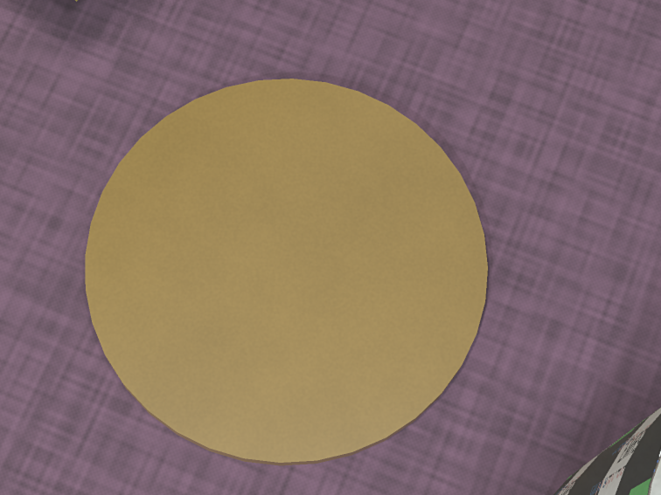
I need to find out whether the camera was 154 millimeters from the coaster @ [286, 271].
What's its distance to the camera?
289 millimeters
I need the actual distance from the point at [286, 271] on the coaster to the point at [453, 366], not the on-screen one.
41 millimeters
